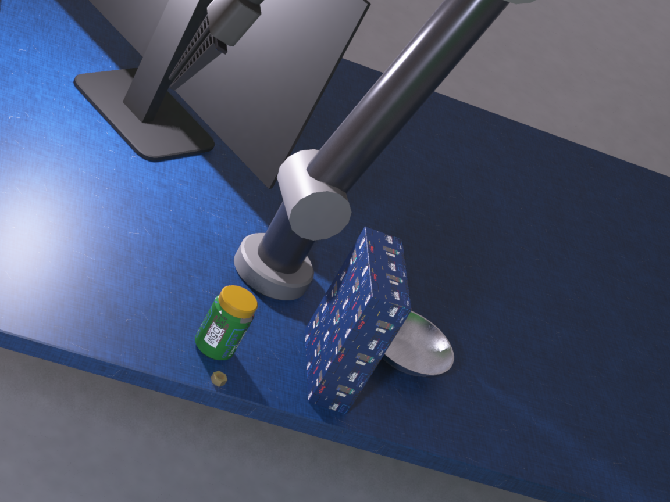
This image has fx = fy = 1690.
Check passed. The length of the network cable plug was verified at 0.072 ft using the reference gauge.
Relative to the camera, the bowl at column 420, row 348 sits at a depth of 9 ft.
